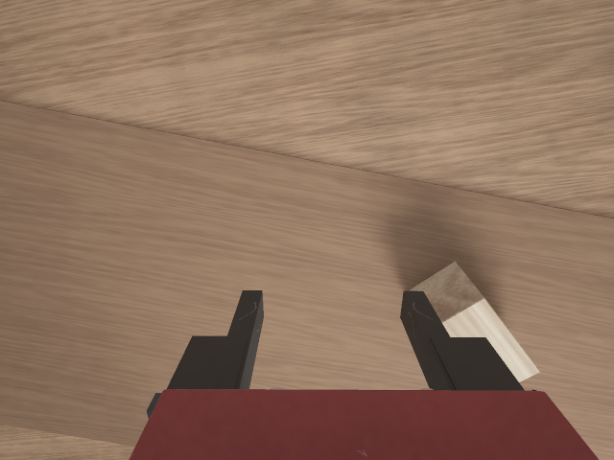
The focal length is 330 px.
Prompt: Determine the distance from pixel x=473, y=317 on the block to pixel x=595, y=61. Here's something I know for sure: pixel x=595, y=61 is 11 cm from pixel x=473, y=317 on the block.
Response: 11 cm

